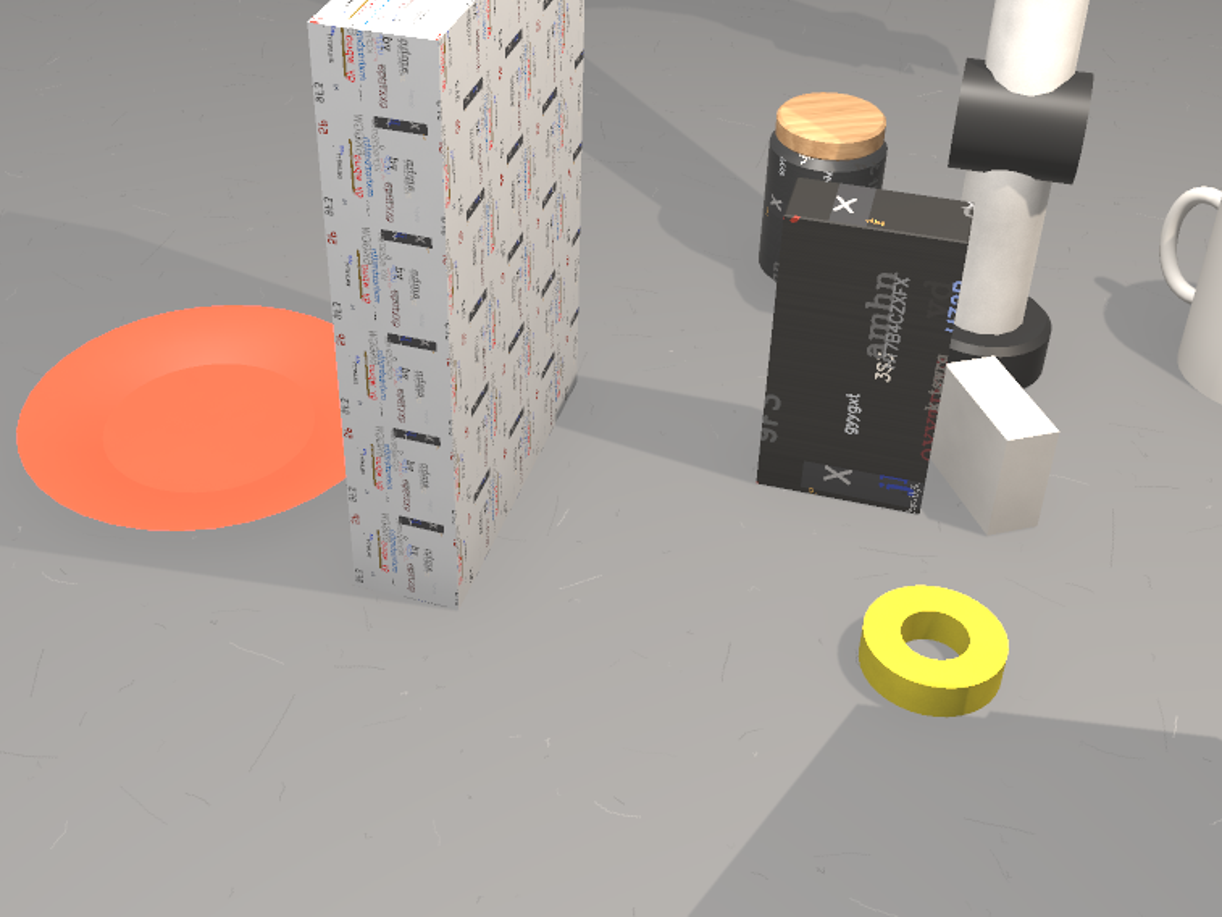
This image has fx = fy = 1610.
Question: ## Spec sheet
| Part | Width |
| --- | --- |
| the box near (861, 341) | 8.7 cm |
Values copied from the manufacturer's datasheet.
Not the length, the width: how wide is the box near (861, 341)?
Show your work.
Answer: Physical span ≈ 8.7 cm, as given
Answer: 8.7 cm
